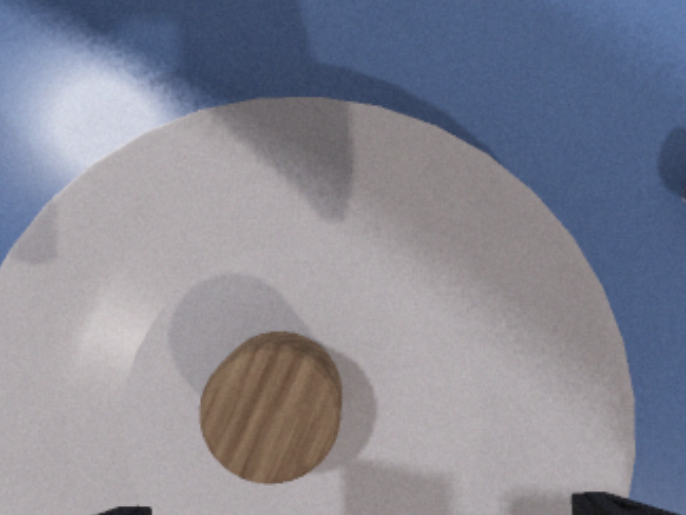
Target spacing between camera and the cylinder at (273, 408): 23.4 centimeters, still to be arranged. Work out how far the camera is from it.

Depth: 21.7 centimeters.

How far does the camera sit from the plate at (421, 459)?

The depth is 24.6 centimeters.

